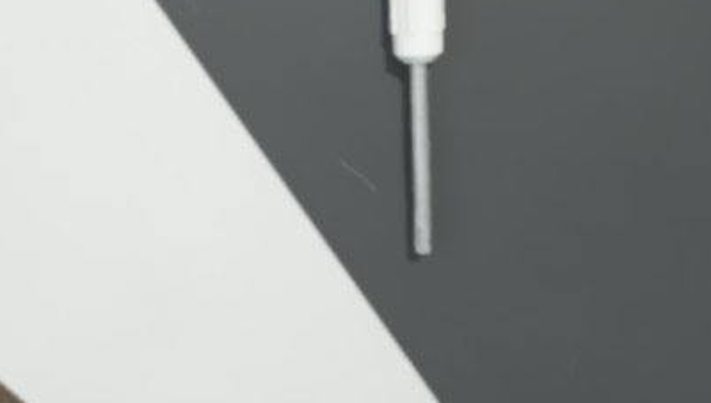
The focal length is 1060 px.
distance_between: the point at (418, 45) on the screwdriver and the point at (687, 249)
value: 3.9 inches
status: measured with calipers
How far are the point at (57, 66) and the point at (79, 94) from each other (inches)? 0.4 inches.
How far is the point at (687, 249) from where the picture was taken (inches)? 11.8 inches.
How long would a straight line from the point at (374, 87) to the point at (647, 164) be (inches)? 3 inches.
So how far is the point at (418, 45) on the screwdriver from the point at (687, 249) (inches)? 3.9 inches.
